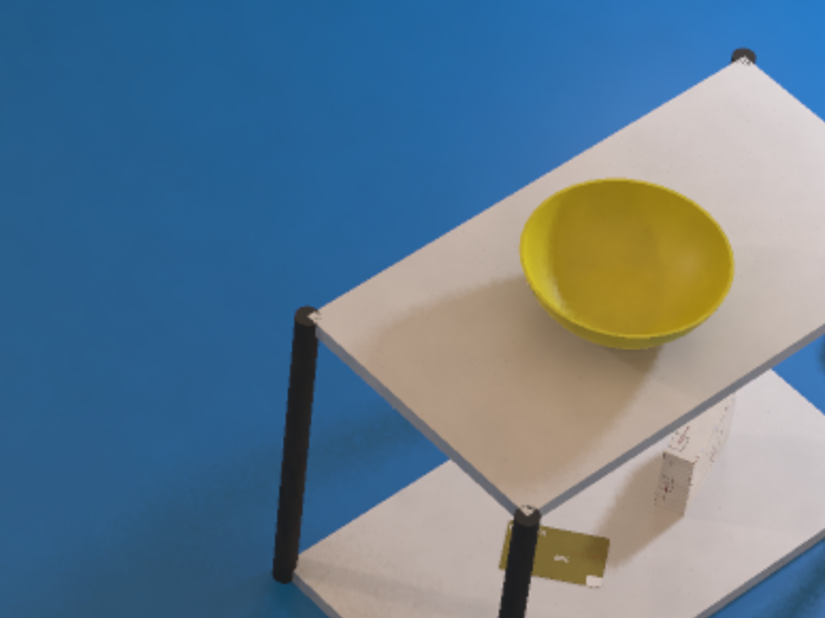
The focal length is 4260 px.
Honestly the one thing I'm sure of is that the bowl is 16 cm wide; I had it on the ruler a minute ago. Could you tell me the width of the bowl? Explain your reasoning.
Physical span: about 16.0 cm (from the question)
So the width is 16.0 cm.
